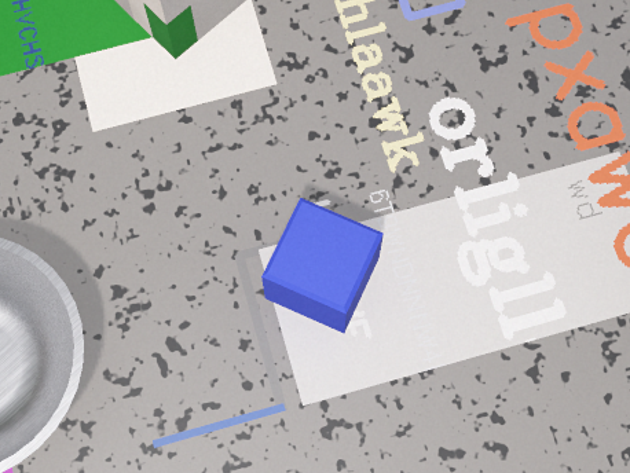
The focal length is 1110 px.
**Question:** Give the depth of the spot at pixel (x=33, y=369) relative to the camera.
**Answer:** Roughly 35.2 centimeters

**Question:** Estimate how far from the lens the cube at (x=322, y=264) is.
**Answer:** Roughly 33.8 centimeters

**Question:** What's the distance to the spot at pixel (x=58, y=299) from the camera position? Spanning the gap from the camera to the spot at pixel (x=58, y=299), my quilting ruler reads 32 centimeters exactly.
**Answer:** 32 centimeters

